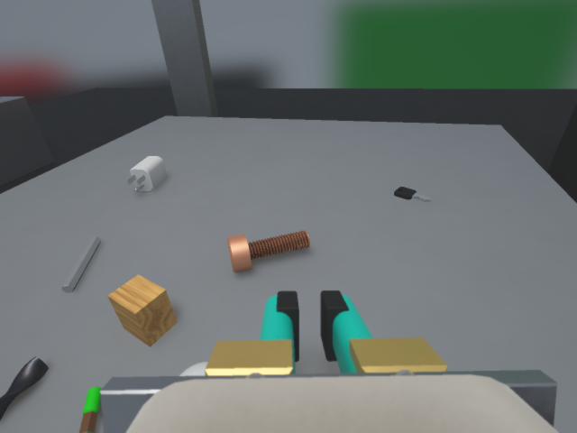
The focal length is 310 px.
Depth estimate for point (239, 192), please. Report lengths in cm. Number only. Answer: 39
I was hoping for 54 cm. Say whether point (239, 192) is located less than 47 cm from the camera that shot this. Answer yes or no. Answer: Yes
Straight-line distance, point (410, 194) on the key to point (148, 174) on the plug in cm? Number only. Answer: 31
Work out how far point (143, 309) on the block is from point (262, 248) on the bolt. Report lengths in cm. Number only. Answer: 10
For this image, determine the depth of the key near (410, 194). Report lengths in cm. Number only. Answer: 36
